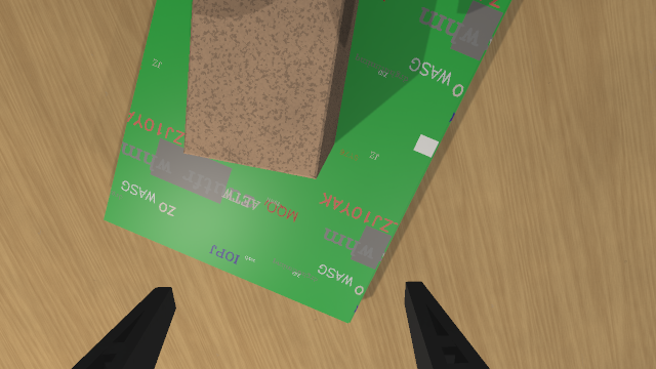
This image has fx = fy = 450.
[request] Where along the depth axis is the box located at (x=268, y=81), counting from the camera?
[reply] That's 0.142 meters.
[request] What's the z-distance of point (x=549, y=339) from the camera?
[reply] The depth is 0.241 meters.
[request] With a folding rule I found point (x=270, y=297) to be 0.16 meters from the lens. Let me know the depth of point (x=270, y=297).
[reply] That's 0.16 meters.
